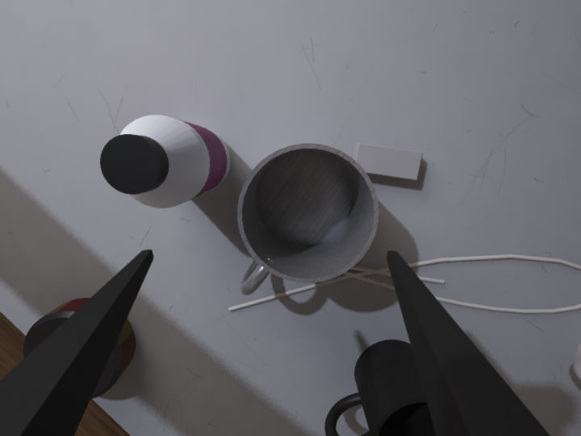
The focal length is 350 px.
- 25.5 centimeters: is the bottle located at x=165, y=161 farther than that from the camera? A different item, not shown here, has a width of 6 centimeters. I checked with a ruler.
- no
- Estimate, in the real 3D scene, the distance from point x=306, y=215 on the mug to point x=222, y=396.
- 19.8 centimeters
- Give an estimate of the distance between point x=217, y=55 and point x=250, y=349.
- 26.3 centimeters
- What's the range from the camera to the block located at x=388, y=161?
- 28.3 centimeters
